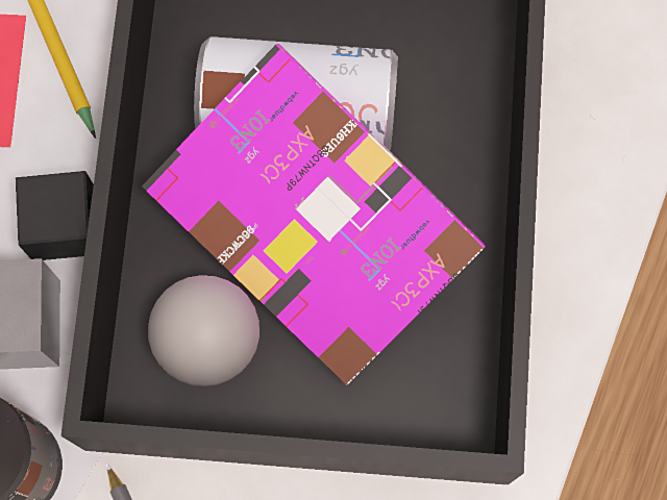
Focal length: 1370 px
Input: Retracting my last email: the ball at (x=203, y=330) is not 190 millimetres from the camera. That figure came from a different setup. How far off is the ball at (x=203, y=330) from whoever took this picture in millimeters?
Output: ~791 millimetres
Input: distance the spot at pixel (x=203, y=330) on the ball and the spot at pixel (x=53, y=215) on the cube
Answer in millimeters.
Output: ~125 millimetres
